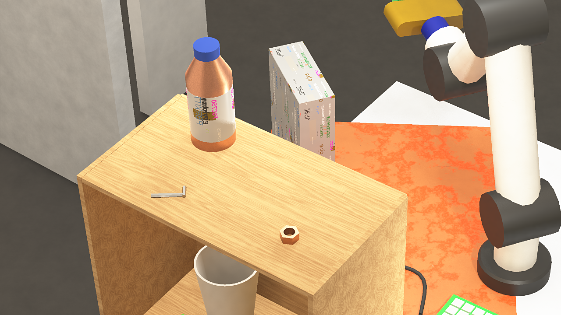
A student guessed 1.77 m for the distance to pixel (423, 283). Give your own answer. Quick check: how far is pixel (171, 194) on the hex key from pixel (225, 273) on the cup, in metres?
The direct distance between pixel (171, 194) on the hex key and pixel (225, 273) on the cup works out to 0.28 m.
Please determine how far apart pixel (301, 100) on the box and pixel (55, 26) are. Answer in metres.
Measured in 3D, the distance from pixel (301, 100) on the box to pixel (55, 26) is 1.23 m.
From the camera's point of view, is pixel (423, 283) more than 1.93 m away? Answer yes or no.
Yes.
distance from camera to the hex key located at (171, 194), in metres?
Along the camera's viewing axis, the hex key located at (171, 194) is 1.57 m out.
